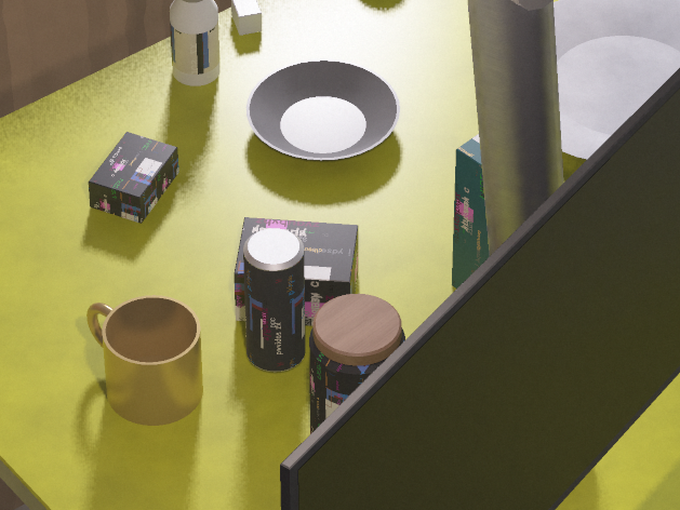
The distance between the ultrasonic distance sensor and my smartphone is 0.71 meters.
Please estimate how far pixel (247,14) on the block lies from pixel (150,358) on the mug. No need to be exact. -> approx 0.5 meters
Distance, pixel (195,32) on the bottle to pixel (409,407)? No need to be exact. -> The distance is about 0.9 meters.
